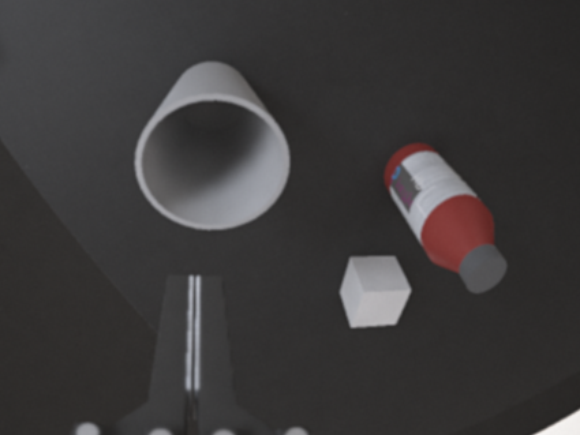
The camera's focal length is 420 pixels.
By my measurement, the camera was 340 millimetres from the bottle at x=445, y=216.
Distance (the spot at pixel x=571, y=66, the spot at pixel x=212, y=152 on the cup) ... 430 millimetres
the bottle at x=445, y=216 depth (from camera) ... 340 millimetres
